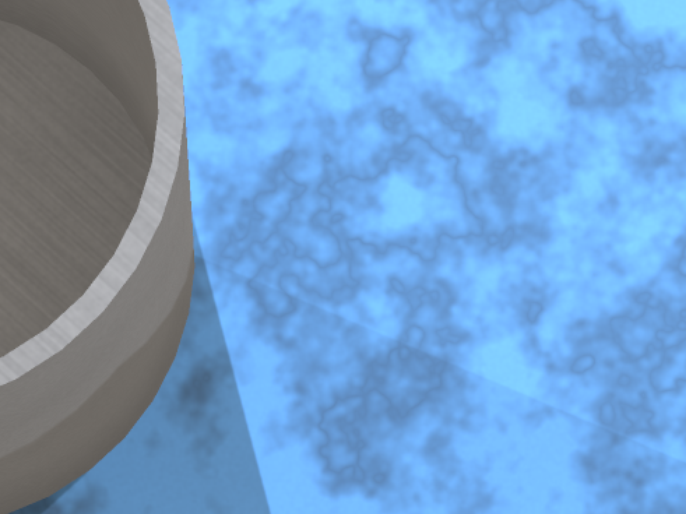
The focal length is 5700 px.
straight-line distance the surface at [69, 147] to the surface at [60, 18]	26 millimetres.
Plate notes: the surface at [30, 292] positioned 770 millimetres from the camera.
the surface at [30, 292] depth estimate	770 millimetres.
